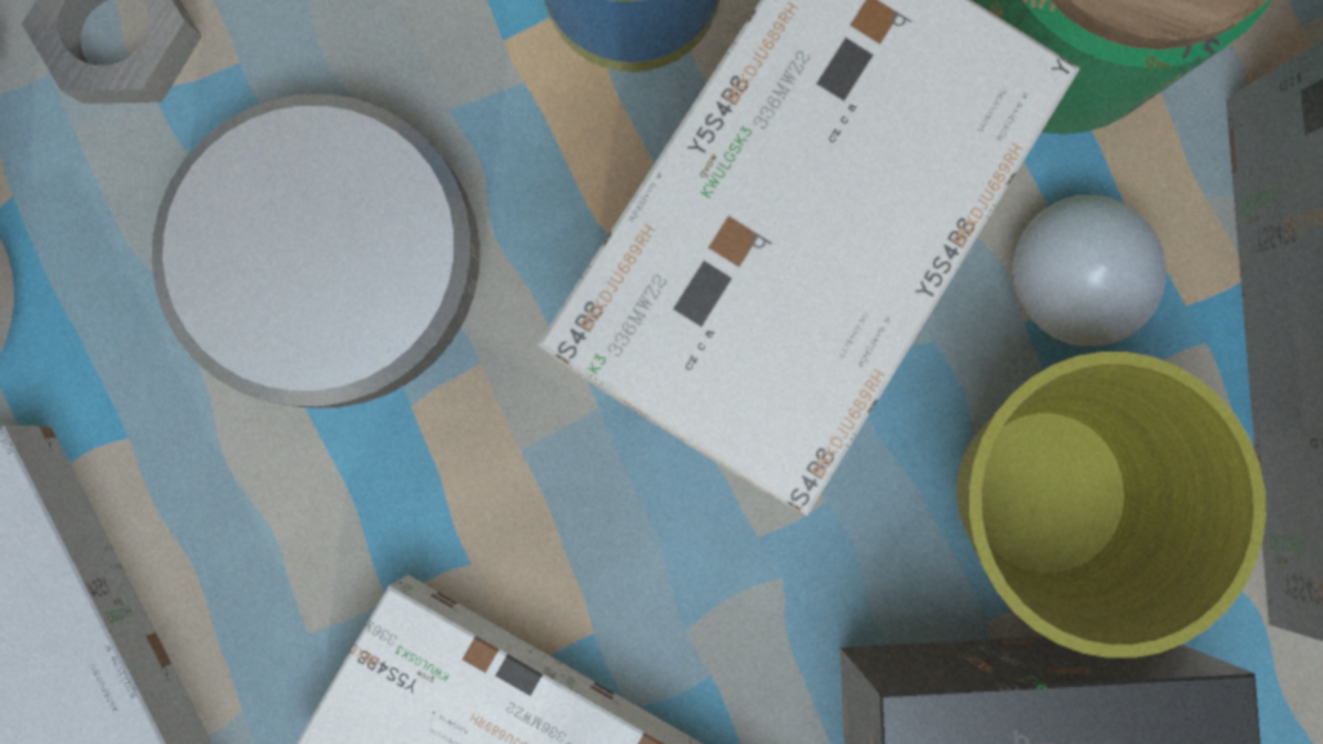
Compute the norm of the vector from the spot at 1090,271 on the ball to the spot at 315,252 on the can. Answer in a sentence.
The Euclidean distance from the spot at 1090,271 on the ball to the spot at 315,252 on the can measures 8.2 inches.

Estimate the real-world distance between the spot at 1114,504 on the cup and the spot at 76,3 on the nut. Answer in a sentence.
The segment joining the spot at 1114,504 on the cup and the spot at 76,3 on the nut has a length of 13 inches.

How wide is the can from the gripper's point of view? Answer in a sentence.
The can has a width of 3.4 inches.

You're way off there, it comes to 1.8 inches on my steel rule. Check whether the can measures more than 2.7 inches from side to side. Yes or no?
No.

